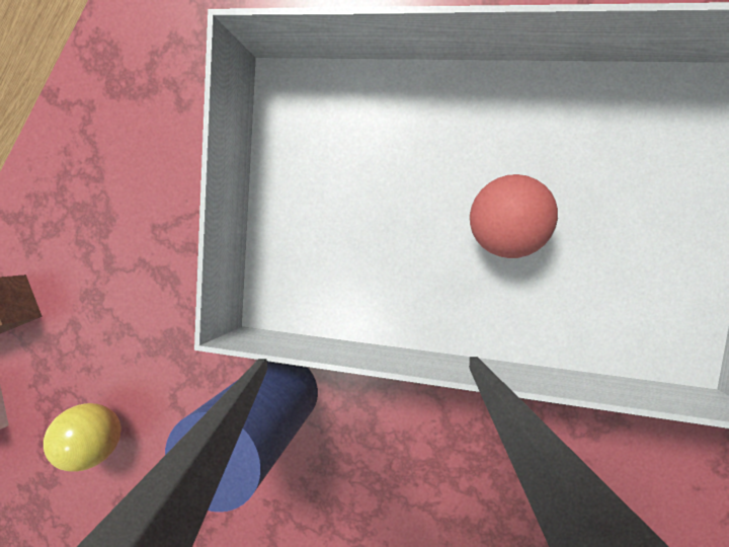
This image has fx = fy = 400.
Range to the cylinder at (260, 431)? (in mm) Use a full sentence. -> Measured from the camera, the cylinder at (260, 431) is 169 mm away.
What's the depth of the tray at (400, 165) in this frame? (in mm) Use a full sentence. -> The tray at (400, 165) has a depth from the camera of 217 mm.
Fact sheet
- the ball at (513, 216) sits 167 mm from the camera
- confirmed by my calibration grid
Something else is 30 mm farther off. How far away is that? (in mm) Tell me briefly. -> That would be 197 mm.
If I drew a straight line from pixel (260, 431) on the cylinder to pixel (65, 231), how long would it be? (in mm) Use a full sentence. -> The segment joining pixel (260, 431) on the cylinder and pixel (65, 231) has a length of 198 mm.
